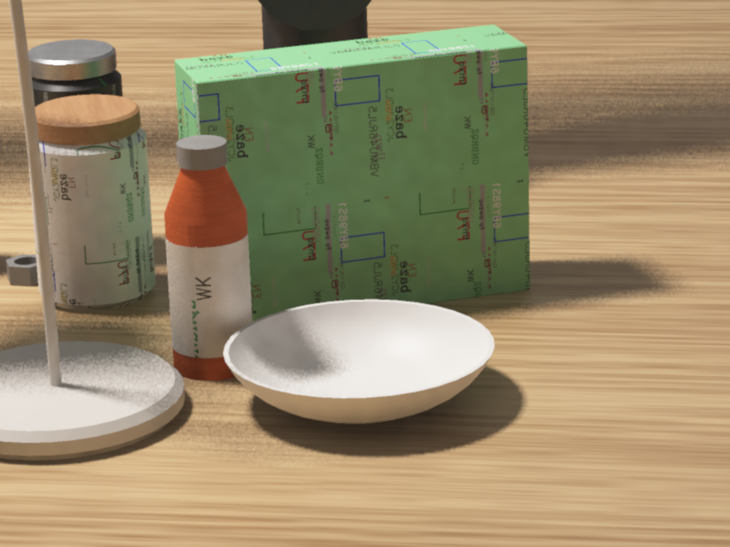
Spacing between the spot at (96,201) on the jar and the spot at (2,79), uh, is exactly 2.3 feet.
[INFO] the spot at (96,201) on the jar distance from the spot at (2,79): 2.3 feet
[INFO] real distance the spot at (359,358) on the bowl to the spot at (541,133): 1.9 feet
